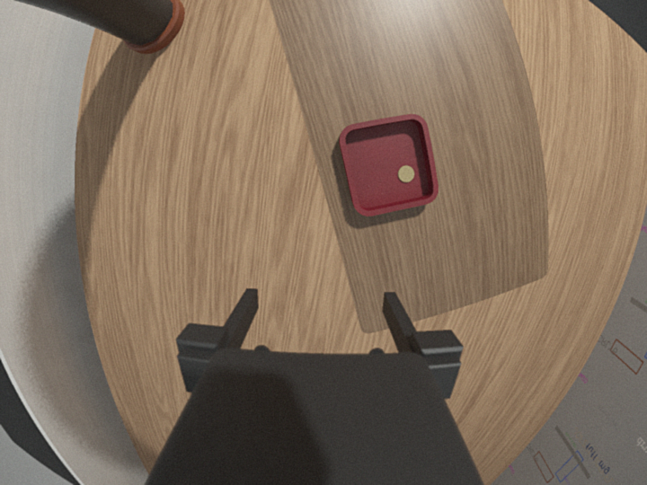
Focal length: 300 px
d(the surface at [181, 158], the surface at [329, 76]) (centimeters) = 20
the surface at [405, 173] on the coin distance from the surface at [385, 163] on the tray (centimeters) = 3
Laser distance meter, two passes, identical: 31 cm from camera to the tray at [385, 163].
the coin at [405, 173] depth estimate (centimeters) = 31
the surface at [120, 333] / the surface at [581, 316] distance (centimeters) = 79
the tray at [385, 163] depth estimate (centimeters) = 31
